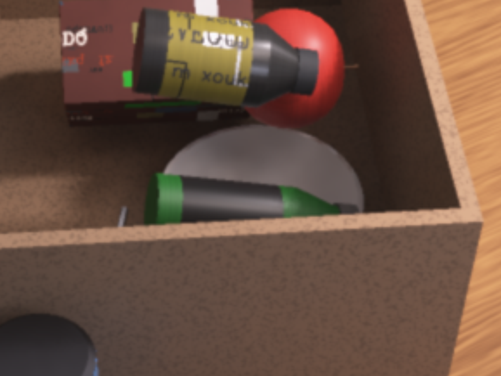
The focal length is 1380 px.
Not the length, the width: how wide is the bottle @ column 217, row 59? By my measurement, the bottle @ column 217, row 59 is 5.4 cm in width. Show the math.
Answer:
True size = 5.4 cm (as stated)
Answer: 5.4 cm
